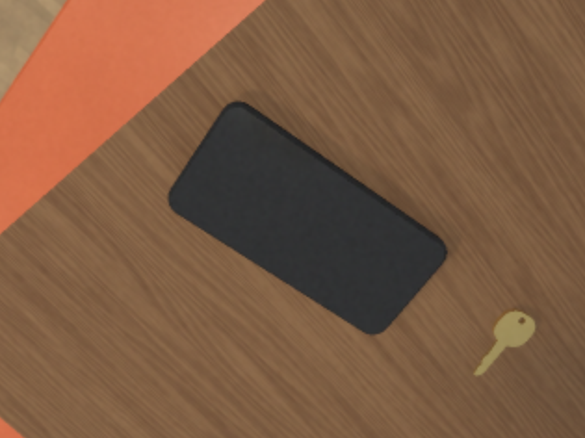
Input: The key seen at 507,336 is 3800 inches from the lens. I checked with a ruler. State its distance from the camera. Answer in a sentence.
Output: I think there's been a mix-up: it looks like 13.6 inches, not 3800 inches.
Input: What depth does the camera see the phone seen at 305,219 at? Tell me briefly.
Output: Around 12.6 inches.
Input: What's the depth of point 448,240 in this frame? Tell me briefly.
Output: 13 inches.
